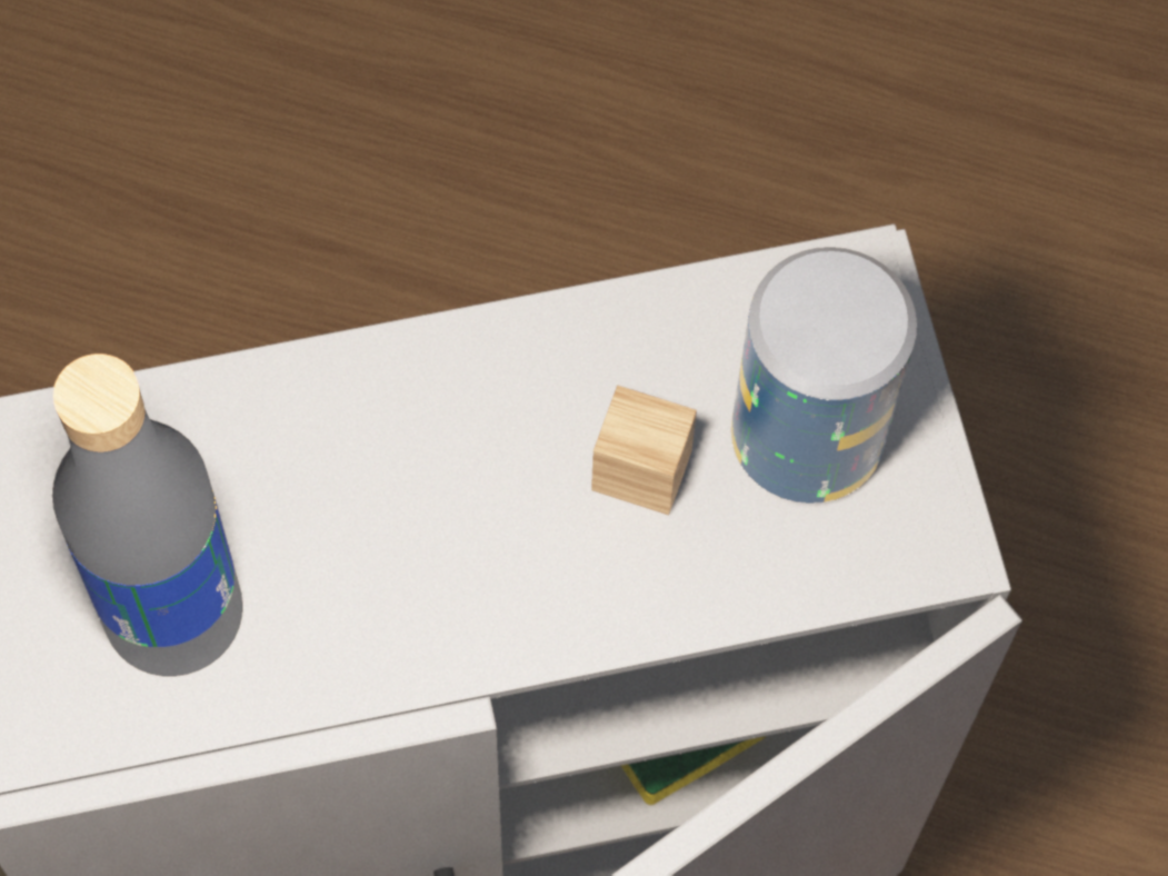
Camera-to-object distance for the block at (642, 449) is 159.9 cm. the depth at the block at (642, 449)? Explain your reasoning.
Distance = 159.9 cm (given)
There's nothing to calculate: the depth is 159.9 cm.
